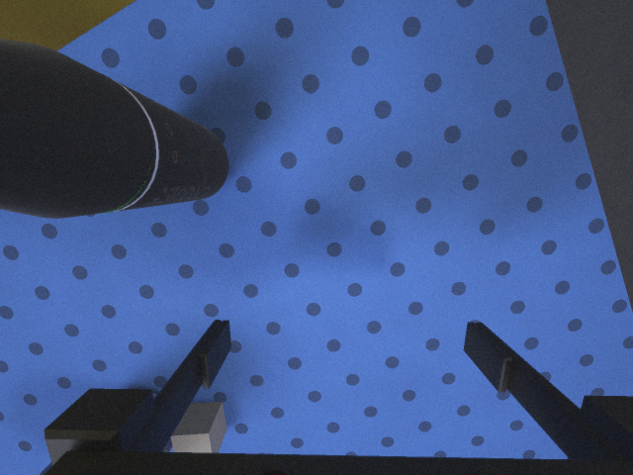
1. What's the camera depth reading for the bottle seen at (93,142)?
Roughly 5.9 centimeters
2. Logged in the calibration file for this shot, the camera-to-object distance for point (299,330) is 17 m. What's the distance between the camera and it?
Roughly 16.7 centimeters. The 17 m figure must have the wrong number or unit.
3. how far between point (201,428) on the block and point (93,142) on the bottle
Roughly 17.3 centimeters
